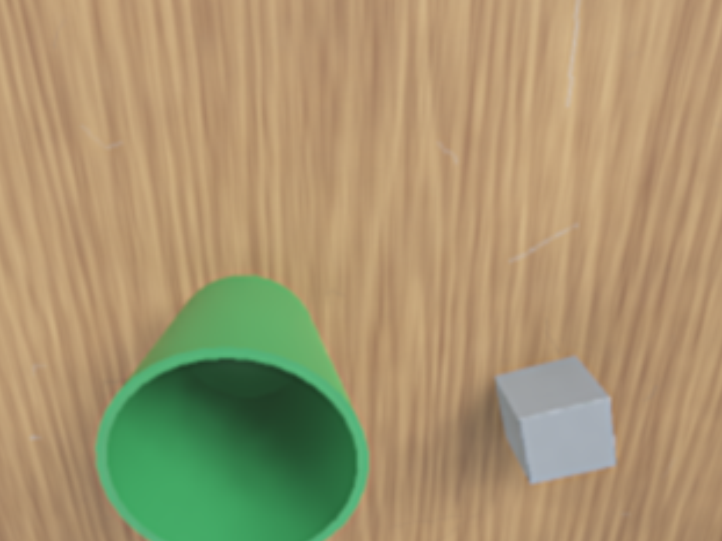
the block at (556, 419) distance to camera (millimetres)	236
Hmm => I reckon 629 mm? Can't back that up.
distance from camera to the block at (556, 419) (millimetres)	236
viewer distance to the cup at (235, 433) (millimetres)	231
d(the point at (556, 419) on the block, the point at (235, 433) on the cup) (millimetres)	112
